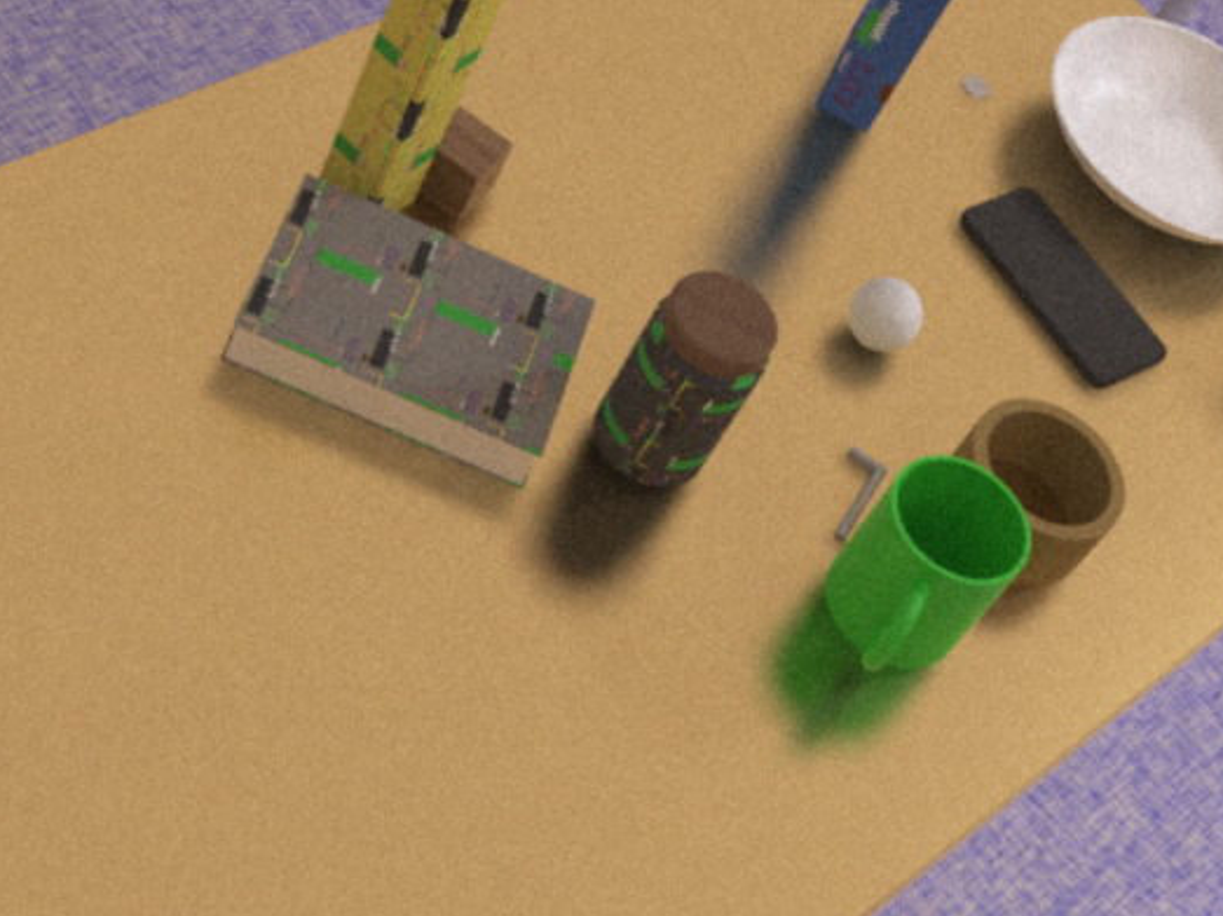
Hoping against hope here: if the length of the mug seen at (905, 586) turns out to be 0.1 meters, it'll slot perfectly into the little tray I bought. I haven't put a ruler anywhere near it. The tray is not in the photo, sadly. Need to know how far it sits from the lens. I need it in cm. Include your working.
Actual size ≈ 11.3 cm
Edges: (855, 643), (996, 479)
Apparent size = √((996 - 855)² + (643 - 479)²) = 216 px
Focal length ≈ 2560 px
Distance = focal length · actual size / apparent size = 2560 · 11.3 / 216 = 133.9 cm
